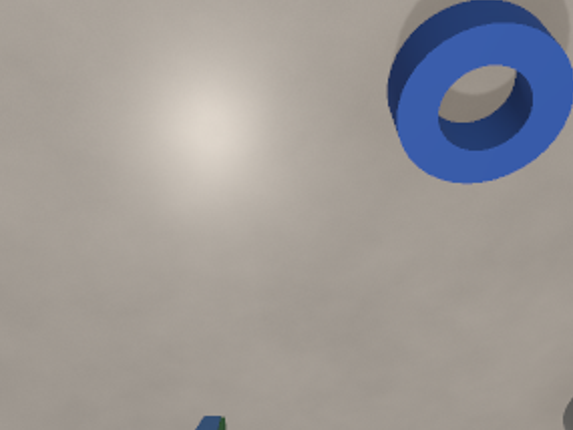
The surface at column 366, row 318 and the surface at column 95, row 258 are 5 in apart.
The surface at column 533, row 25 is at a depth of 9 in.
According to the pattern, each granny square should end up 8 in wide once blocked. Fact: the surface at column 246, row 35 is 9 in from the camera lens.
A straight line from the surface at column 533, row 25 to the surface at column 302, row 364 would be 7 in long.
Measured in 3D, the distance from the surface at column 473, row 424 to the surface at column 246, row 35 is 10 in.
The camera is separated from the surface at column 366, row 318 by 12 in.
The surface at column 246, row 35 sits 9 in from the camera.
